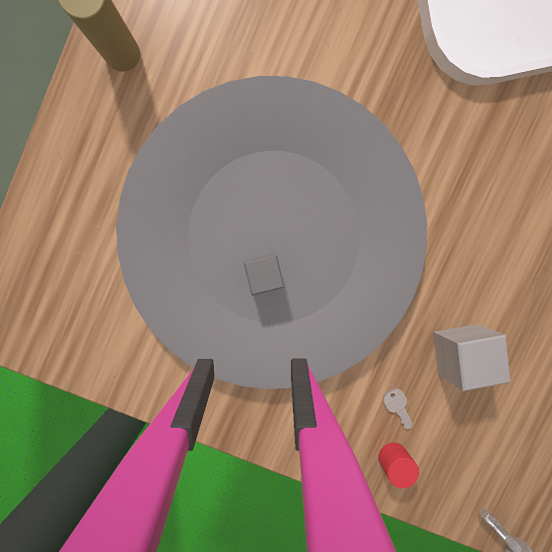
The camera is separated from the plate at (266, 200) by 26.2 cm.
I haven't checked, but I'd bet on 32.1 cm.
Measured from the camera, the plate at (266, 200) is 26.2 cm away.
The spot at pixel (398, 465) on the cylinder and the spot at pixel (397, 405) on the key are 4.5 cm apart.
